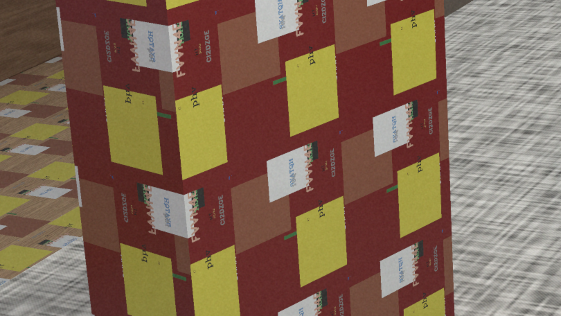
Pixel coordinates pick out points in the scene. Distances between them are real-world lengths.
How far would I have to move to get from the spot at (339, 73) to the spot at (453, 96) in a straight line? 44.1 cm
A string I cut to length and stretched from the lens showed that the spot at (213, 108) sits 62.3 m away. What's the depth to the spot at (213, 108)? About 62.3 cm, going by the photo. Is 62.3 m a typo?
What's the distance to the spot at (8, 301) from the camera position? 82.2 cm
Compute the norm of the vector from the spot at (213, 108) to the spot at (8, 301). 24.6 cm
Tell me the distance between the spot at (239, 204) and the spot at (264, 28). 7 cm
